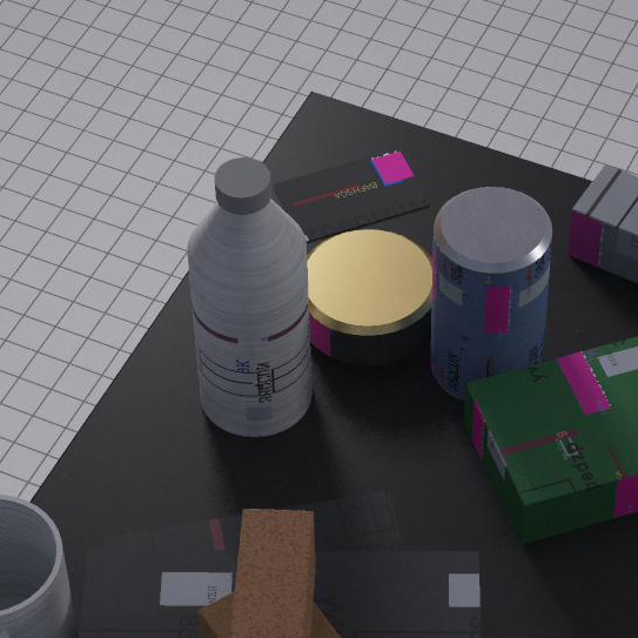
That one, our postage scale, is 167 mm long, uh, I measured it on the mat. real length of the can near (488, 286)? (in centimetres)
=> 11 cm
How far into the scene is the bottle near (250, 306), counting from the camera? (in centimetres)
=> 136 cm
